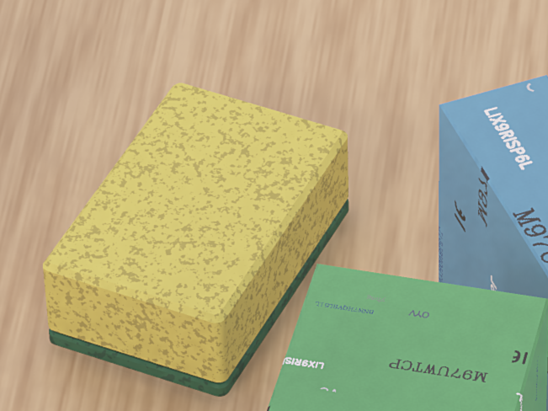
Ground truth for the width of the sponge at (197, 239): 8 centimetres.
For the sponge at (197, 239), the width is 8 centimetres.
